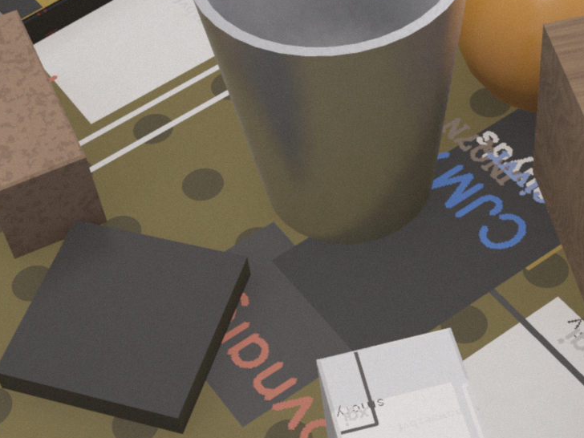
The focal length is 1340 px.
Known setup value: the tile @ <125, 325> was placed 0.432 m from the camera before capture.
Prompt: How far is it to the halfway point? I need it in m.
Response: 0.216 m

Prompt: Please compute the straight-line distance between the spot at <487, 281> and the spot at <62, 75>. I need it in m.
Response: 0.189 m

